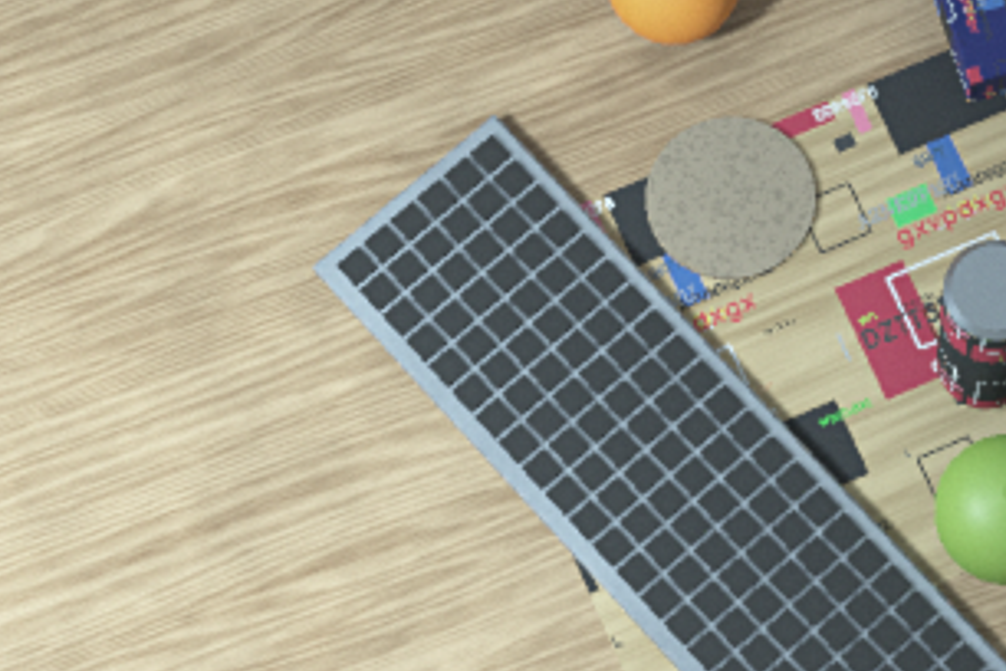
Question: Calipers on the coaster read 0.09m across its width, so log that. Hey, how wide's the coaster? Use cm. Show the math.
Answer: Real size ≈ 9.0 cm (as stated)
So the width is 9.0 cm.
